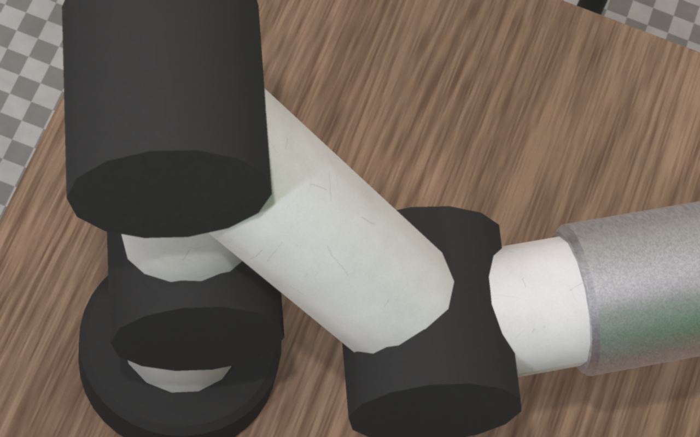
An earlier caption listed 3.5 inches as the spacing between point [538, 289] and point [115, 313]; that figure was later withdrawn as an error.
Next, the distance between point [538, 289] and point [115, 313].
roughly 7.7 inches

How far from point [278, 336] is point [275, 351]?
roughly 4.5 inches

